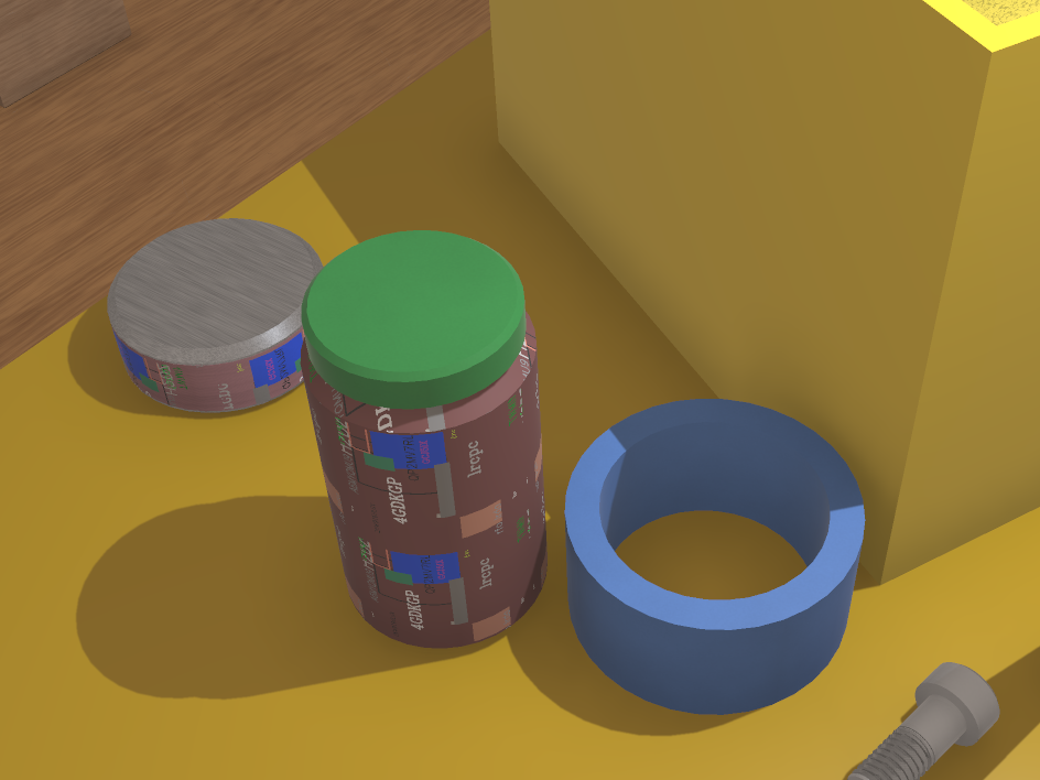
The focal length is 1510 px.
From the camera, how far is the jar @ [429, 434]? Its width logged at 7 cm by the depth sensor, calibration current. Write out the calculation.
Physical size ≈ 7.0 cm, as given
Edges: (321, 461), (539, 417)
Size in the image = sqrt((539 - 321)^2 + (461 - 417)^2) = 222 px
Depth = focal length * physical size / size in the image = 1510 * 7.0 / 222 = 47.6 cm
